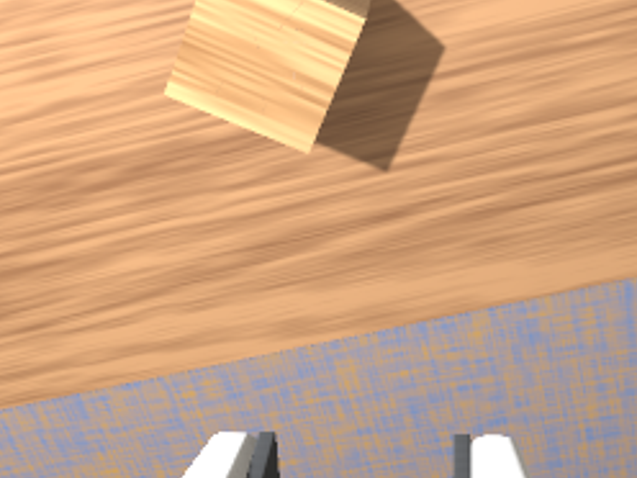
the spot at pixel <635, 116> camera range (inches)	15
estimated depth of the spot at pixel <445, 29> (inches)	14.7
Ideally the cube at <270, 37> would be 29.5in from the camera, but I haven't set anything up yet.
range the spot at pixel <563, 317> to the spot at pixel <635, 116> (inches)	4
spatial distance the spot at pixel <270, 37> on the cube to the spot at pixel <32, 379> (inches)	9.2
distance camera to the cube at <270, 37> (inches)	12.9
